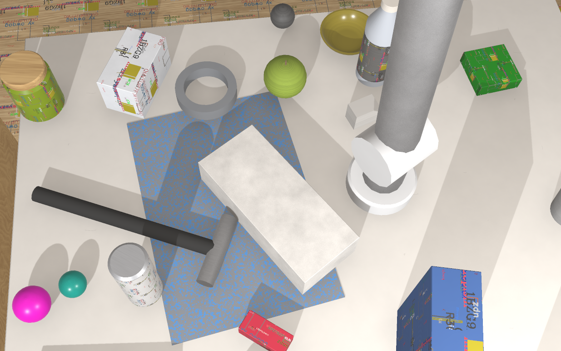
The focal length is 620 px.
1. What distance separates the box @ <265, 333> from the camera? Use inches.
34.1 in
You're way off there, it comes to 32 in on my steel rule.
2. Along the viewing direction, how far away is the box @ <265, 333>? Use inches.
32 in
